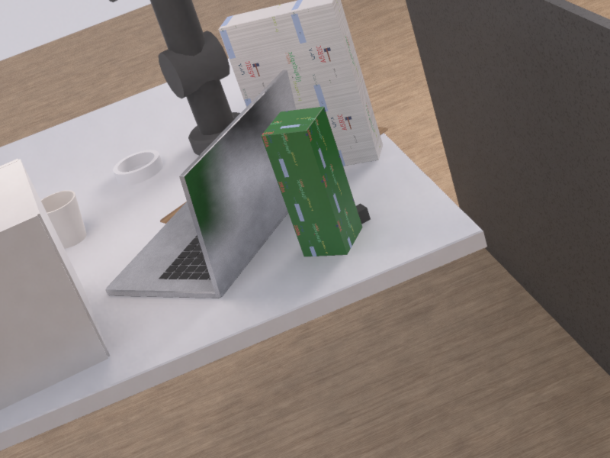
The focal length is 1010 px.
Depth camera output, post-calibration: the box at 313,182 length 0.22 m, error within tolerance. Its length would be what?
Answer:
0.22 m
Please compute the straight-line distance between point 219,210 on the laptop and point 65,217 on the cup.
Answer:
Around 0.41 m
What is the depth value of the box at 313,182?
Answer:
Around 1.41 m
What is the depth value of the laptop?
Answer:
Around 1.44 m
